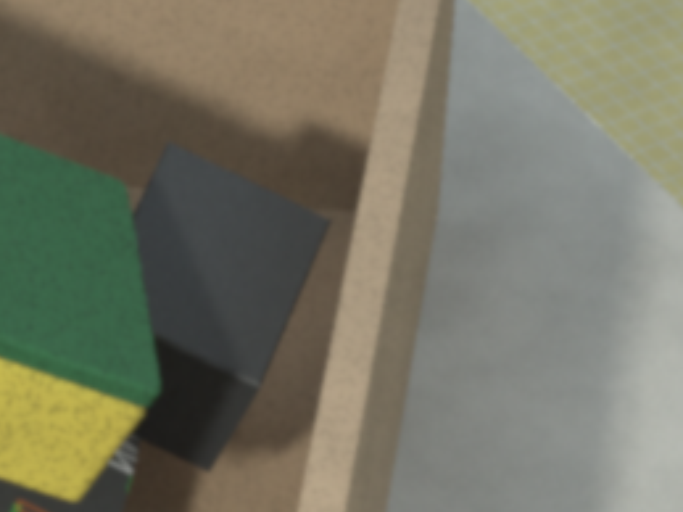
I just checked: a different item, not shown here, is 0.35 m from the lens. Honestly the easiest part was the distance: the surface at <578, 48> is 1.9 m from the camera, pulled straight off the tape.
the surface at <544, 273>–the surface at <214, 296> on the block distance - 0.121 m
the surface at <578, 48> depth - 1.9 m
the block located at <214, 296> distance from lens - 0.592 m
